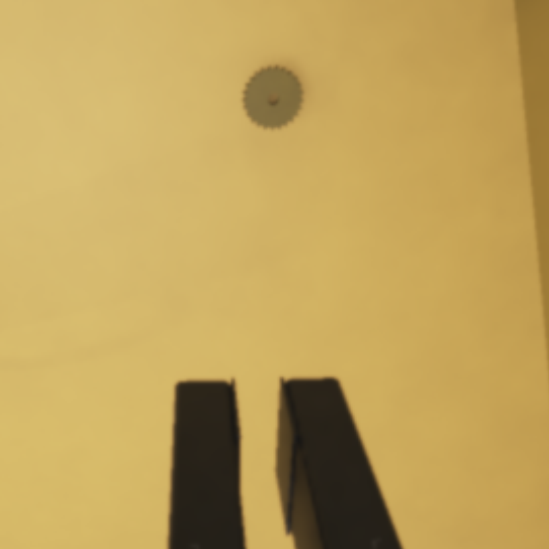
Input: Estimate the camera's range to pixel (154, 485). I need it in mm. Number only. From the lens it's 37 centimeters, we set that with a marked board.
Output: 370
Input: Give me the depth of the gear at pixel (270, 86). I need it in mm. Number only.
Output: 269
